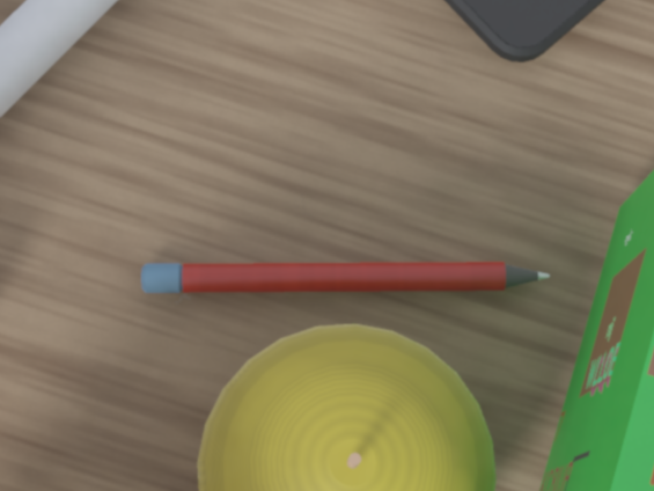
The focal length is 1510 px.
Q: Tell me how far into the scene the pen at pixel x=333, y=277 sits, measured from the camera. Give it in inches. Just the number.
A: 15.5
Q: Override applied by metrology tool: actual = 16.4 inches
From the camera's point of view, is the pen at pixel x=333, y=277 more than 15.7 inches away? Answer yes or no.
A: Yes.
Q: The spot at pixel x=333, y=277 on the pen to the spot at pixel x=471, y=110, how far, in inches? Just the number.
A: 2.6
